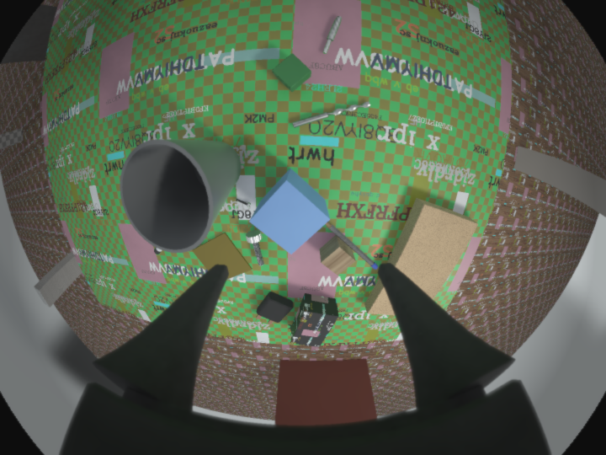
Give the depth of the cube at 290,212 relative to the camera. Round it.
The cube at 290,212 is at a depth of 19 cm.
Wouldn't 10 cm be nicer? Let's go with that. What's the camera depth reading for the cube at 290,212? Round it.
The camera sees the cube at 290,212 at a depth of 19 cm.
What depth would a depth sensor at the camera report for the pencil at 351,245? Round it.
In camera coordinates, the pencil at 351,245 has a depth of 26 cm.
